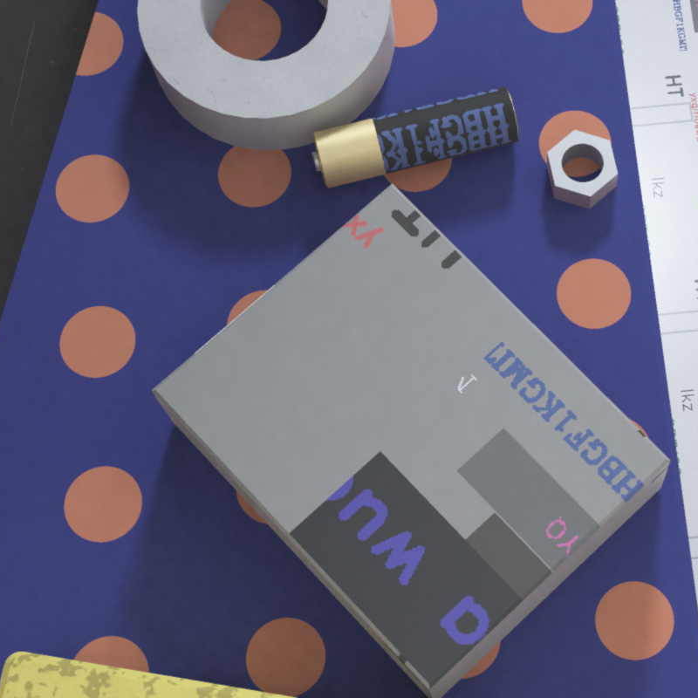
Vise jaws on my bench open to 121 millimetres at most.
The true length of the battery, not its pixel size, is 51 millimetres.
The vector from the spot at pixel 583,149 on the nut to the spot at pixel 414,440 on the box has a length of 94 millimetres.
